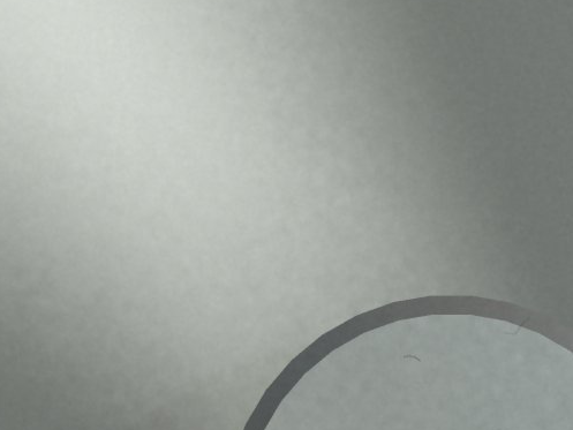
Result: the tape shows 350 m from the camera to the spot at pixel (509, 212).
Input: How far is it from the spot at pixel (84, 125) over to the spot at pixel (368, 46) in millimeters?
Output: 62 mm.
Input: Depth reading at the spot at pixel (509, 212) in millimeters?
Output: 350 m can't be right. It looks like about 349 mm.
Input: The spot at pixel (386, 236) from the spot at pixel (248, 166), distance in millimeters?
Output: 33 mm.
